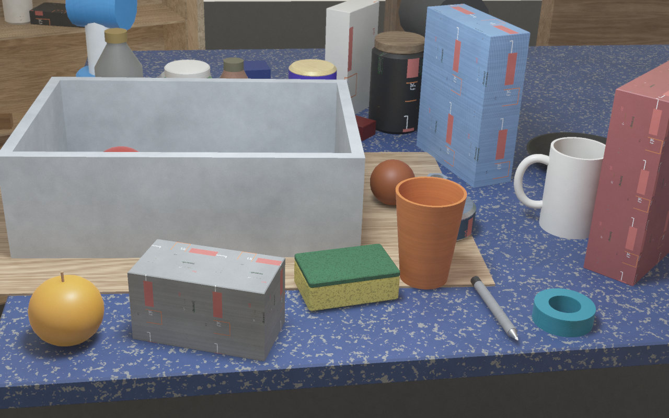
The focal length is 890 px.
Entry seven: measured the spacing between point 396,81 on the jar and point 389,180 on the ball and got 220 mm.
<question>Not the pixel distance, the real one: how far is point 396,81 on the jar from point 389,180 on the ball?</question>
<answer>220 mm.</answer>
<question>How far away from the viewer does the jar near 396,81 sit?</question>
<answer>About 1080 mm.</answer>
